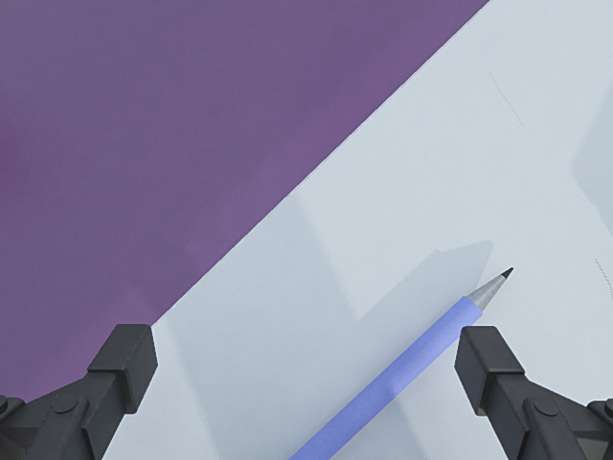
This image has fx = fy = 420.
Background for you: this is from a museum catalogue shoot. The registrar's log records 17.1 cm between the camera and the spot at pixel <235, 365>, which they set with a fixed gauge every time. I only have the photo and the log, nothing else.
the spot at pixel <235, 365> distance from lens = 17.1 cm
